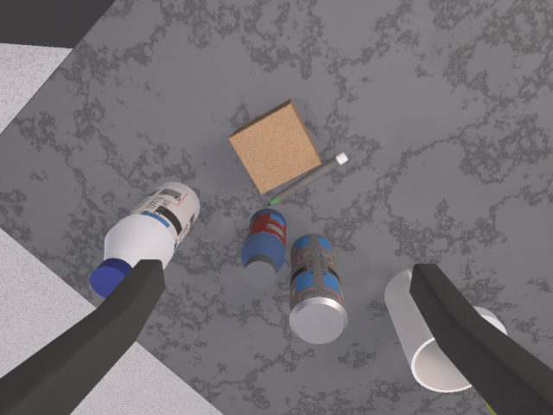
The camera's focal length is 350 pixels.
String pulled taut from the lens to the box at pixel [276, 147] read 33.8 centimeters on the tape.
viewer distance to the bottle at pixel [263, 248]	34.2 centimeters
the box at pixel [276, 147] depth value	33.8 centimeters
